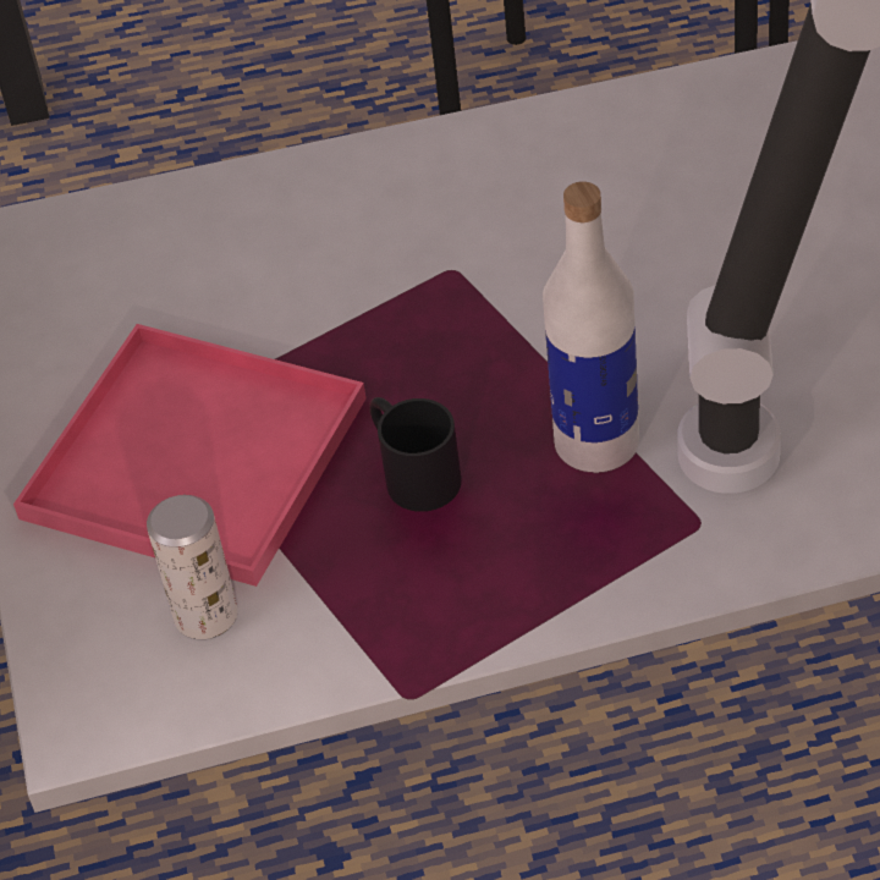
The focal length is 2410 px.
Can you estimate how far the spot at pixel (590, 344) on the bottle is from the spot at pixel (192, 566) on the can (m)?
roughly 0.37 m

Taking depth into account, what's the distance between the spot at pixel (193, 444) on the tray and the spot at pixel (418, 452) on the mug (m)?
roughly 0.2 m

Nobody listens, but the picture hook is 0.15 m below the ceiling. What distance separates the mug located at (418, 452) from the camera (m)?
roughly 2.14 m

